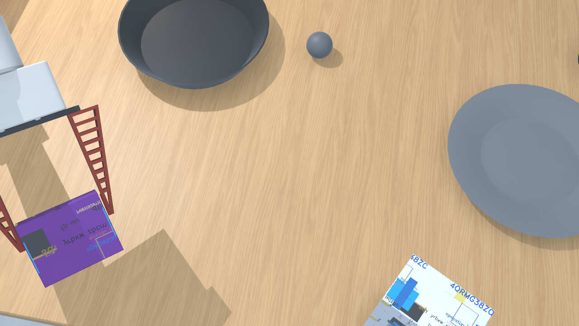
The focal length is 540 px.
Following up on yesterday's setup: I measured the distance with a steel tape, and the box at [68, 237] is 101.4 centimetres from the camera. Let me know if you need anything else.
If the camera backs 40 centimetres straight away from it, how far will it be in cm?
141.4
